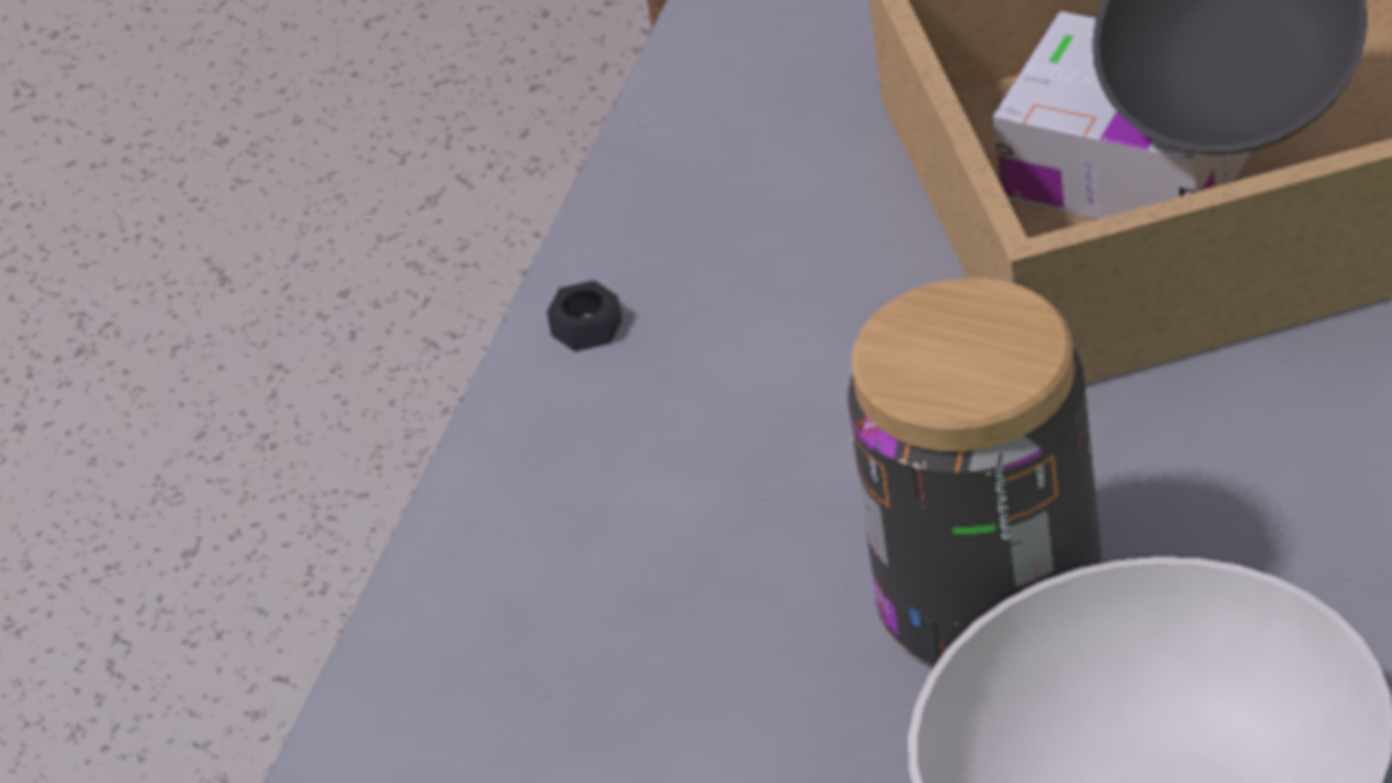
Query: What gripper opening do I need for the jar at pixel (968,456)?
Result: about 8 cm
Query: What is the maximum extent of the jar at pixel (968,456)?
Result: about 12 cm
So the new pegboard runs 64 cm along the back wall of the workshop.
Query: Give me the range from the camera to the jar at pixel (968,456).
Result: about 176 cm
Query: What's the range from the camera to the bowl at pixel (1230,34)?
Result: about 201 cm
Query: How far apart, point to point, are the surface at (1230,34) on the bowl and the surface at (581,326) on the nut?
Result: about 29 cm
